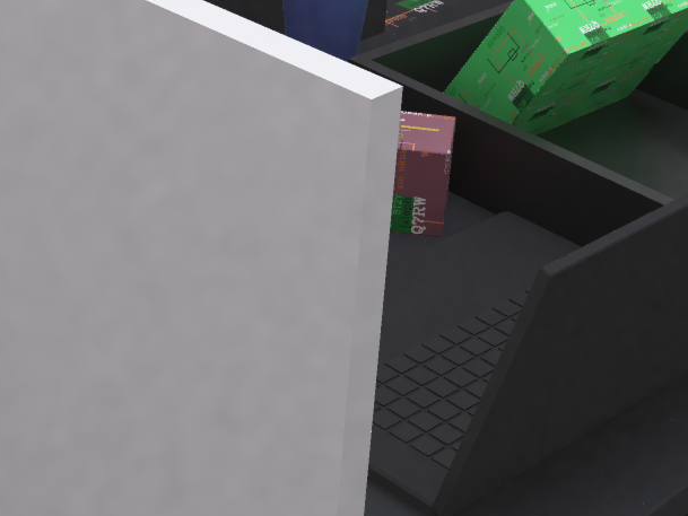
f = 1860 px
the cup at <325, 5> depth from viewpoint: 162.9 centimeters
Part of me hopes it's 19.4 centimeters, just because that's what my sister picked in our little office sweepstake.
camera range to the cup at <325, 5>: 162.9 centimeters
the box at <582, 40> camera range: 149.5 centimeters
